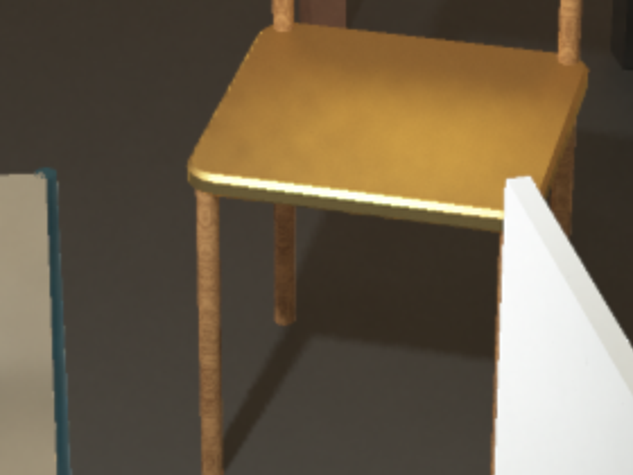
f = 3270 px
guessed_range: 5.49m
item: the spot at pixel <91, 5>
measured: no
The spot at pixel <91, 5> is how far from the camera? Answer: Approx. 5.36m
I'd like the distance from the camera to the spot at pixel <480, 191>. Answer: Approx. 3.95m
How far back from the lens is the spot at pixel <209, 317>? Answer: Approx. 4.09m
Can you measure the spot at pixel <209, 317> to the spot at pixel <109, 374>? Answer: Approx. 0.38m
